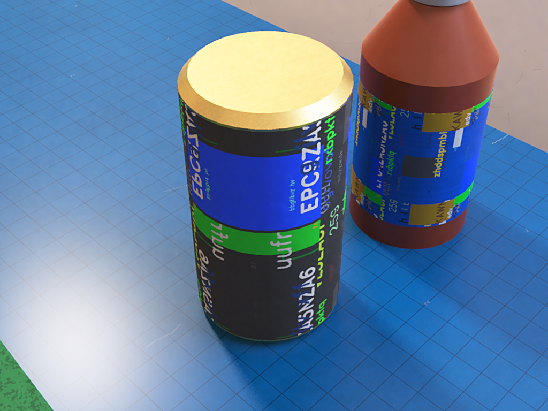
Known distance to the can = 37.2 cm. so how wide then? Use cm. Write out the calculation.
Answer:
Depth = 37.2 cm (your figure)
Edges: (188, 194), (346, 178)
Apparent size = sqrt((346 - 188)^2 + (194 - 178)^2) = 159 px
Focal length: about 770 px
Physical size = depth * apparent size / focal length = 37.2 * 159 / 770 = 7.7 cm
